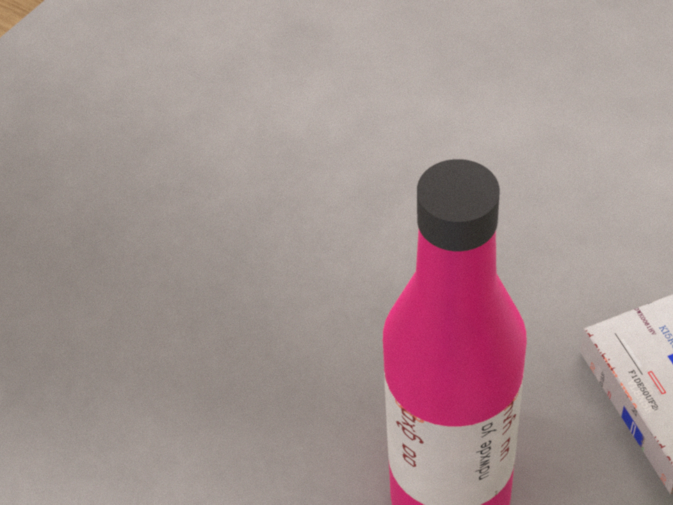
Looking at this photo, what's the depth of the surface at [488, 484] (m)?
Relative to the camera, the surface at [488, 484] sits at a depth of 0.595 meters.

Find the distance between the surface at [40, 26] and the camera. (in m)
Relative to the camera, the surface at [40, 26] sits at a depth of 0.888 meters.

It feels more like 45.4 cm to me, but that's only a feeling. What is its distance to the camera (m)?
The surface at [40, 26] is at a depth of 0.888 meters.

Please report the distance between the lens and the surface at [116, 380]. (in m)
The range from the camera to the surface at [116, 380] is 0.709 meters.

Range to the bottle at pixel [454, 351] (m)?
Seen from the camera, the bottle at pixel [454, 351] lies at a depth of 0.517 meters.

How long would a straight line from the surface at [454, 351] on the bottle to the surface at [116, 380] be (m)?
The segment joining the surface at [454, 351] on the bottle and the surface at [116, 380] has a length of 0.254 meters.

